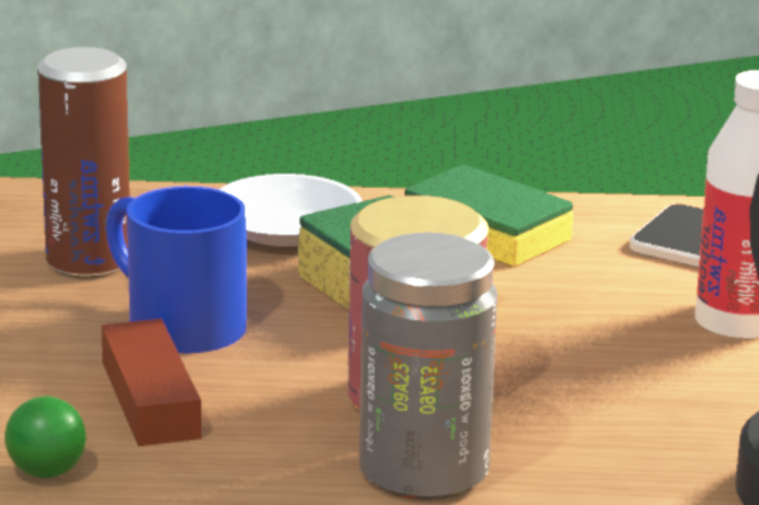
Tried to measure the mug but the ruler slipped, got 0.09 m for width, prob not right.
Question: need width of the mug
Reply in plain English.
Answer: The width across the mug works out to 0.07 m.

